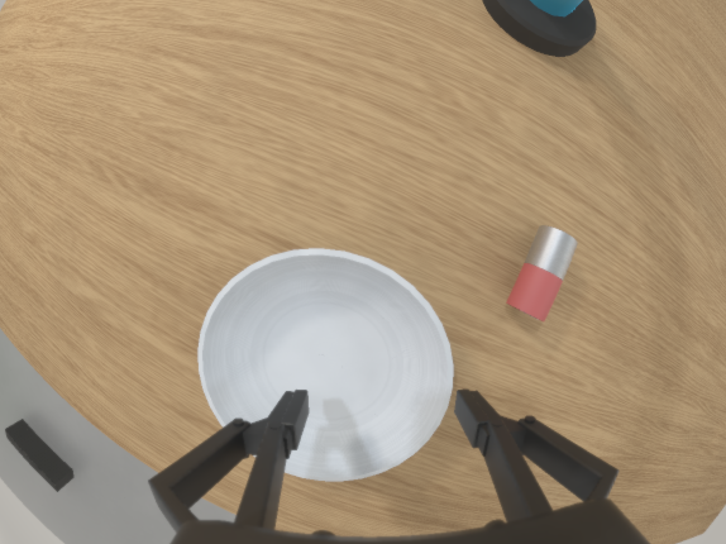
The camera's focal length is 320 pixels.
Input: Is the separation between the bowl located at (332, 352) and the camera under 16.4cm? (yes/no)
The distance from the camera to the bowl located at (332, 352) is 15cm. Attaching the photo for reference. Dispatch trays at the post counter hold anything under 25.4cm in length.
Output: yes
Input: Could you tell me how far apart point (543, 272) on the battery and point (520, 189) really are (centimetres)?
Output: It comes to 4.4cm.
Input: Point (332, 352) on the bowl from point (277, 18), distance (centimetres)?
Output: Straight line: 18cm.
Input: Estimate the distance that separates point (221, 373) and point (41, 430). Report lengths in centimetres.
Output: It comes to 225.3cm.
